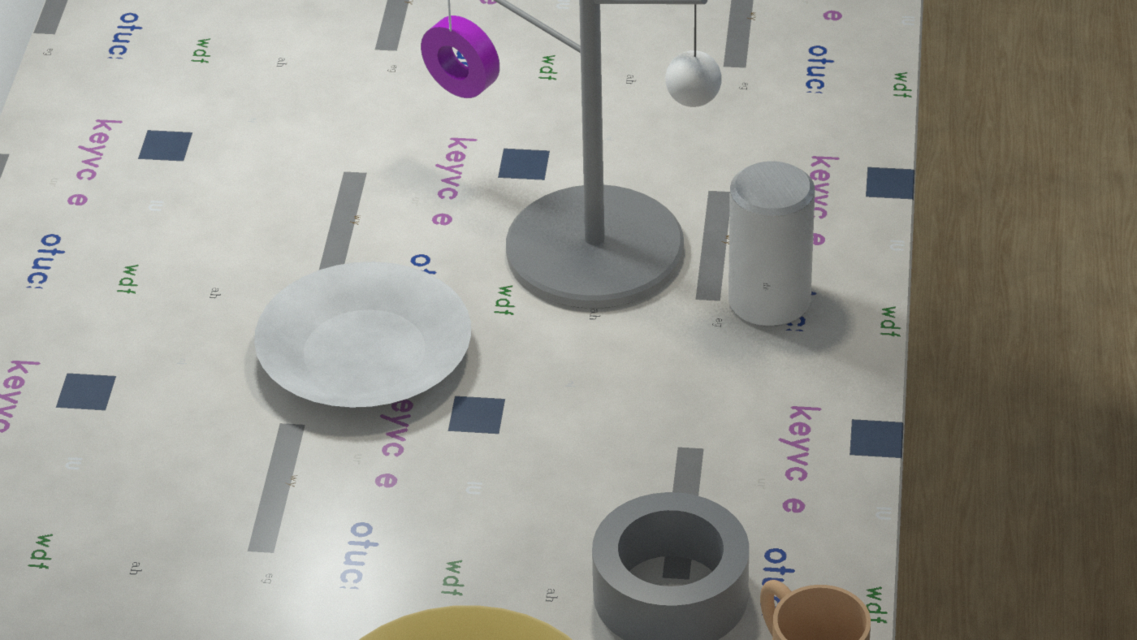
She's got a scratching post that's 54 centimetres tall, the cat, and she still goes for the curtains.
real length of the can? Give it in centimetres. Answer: 13 centimetres
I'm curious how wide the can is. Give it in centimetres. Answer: 6 centimetres
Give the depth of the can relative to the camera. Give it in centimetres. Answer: 248 centimetres
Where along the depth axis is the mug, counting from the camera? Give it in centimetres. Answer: 224 centimetres
